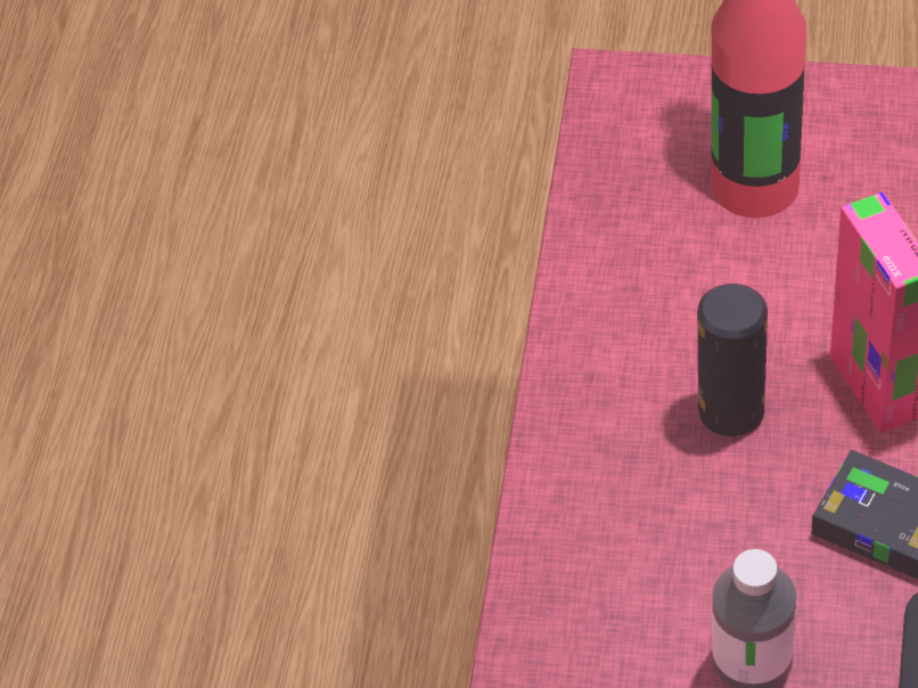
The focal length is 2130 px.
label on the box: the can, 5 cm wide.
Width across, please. 5 cm
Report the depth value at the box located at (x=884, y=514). 159 cm
